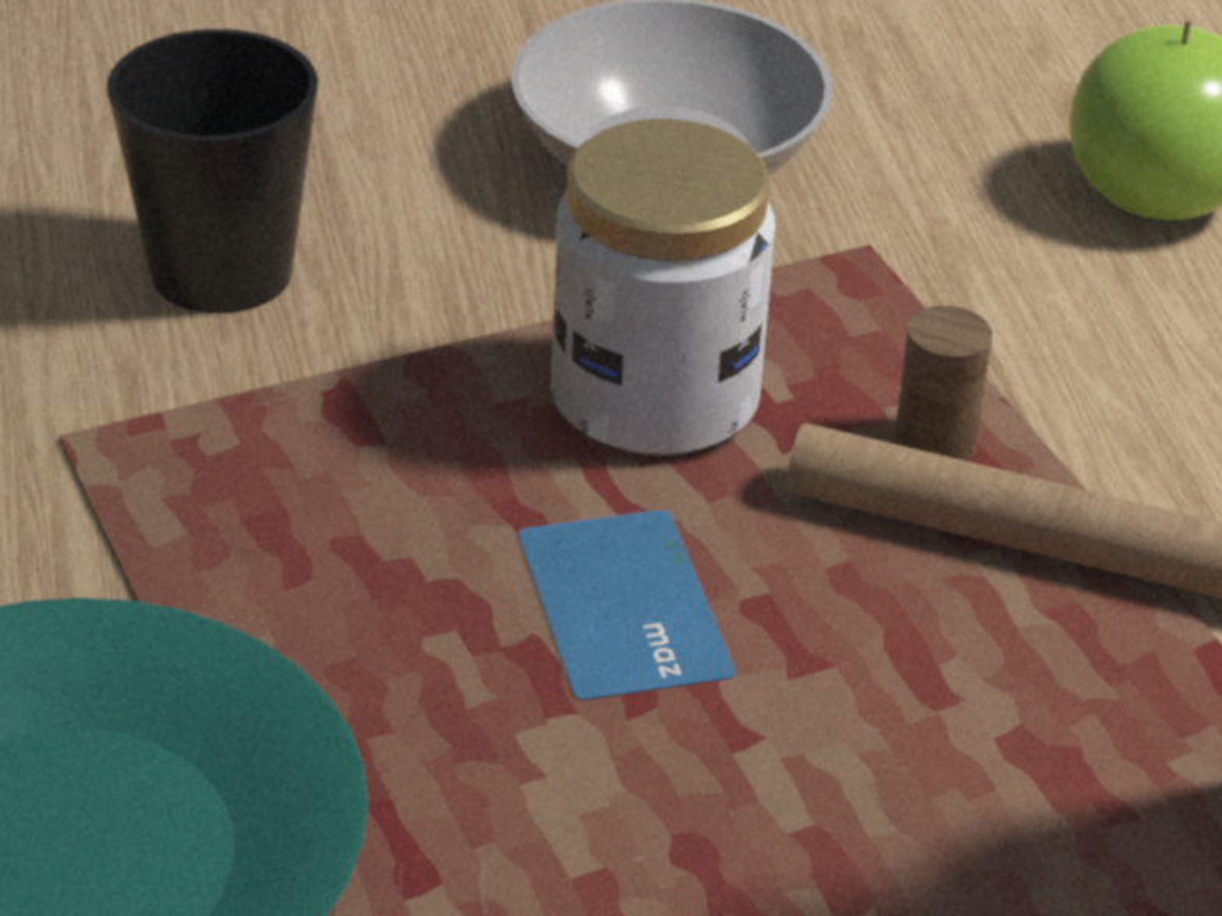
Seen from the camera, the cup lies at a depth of 1084 mm.
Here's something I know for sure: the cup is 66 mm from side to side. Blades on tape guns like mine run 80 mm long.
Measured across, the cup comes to 66 mm.
